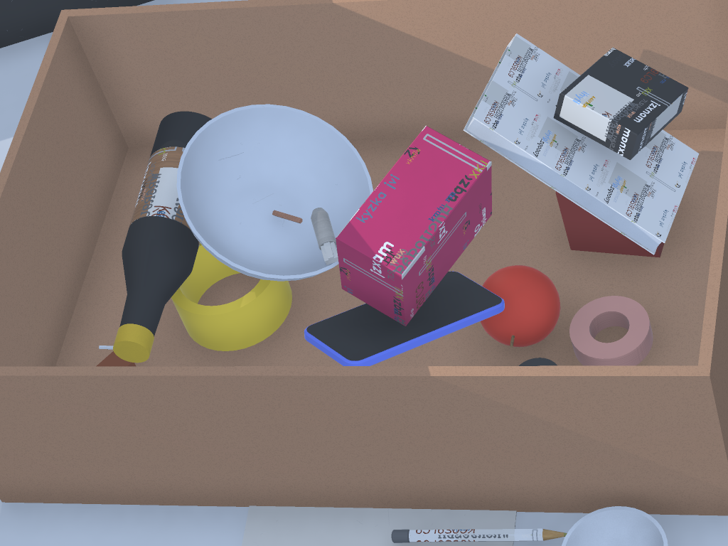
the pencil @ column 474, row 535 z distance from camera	1.72 metres
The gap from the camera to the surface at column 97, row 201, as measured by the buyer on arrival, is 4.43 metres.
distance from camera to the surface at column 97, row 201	4.43 metres
